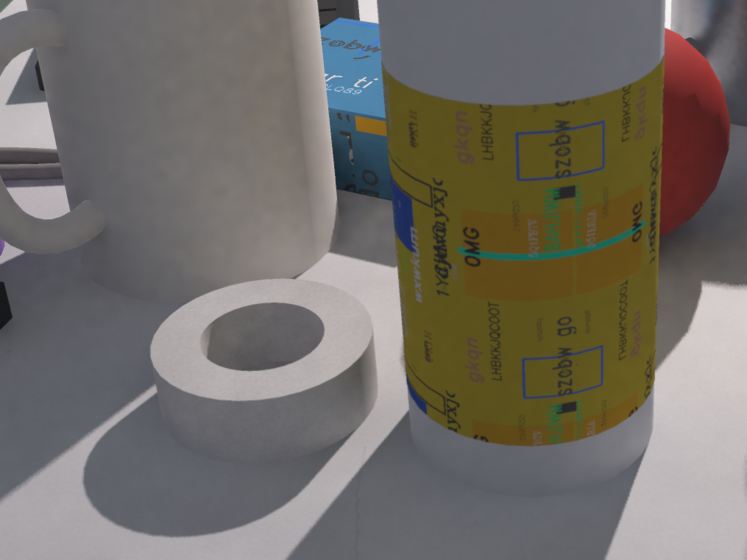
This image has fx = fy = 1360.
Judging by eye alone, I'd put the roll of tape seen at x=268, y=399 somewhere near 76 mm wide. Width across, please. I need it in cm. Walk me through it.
Distance ≈ 34.1 cm
Opposite edges: (156, 387), (375, 354)
Size in pixels = √((375 − 156)² + (387 − 354)²) = 221 px
Physical size = distance × size in pixels / focal length = 34.1 × 221 / 1360 = 5.5 cm
